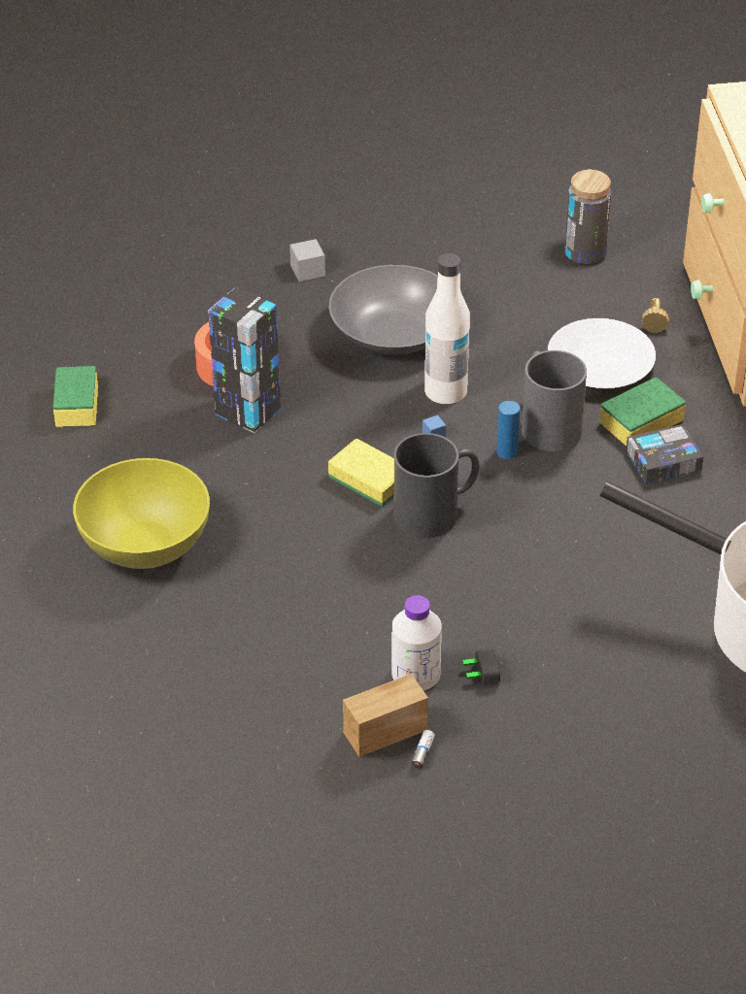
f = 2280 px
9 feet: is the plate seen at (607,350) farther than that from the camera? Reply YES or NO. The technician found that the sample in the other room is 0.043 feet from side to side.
YES
